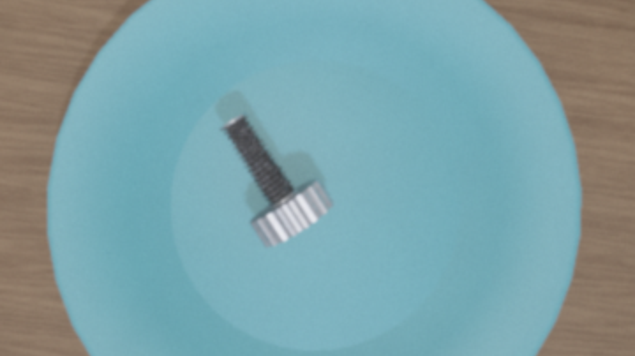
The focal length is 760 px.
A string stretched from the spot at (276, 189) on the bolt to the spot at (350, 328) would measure 0.085m.
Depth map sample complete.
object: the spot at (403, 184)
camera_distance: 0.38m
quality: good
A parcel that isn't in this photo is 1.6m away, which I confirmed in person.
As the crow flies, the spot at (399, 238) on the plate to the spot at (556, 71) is 0.118m.
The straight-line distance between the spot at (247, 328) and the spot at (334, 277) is 0.05m.
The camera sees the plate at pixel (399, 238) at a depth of 0.382m.
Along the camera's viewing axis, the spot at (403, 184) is 0.38m out.
